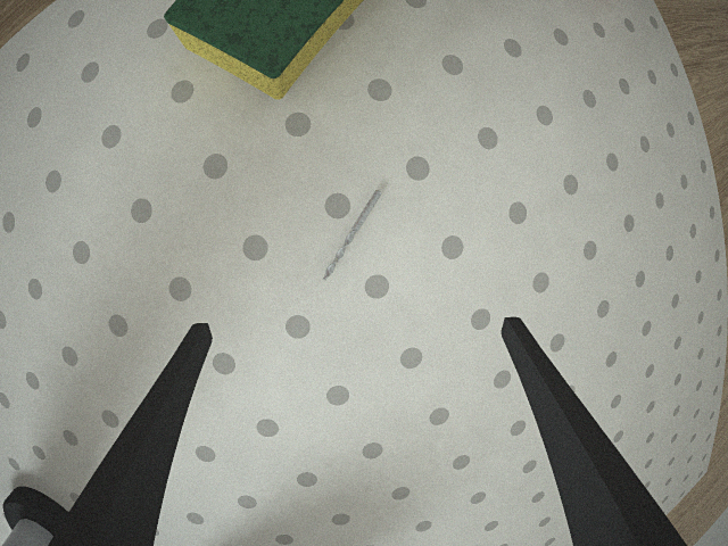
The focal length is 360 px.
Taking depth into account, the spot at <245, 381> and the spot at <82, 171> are 15 centimeters apart.
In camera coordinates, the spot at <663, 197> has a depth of 21.7 centimeters.
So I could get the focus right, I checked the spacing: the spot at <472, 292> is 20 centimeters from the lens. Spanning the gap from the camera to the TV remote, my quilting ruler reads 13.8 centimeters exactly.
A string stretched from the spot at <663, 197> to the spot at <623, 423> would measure 19.8 centimeters.
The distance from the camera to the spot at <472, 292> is 20 centimeters.
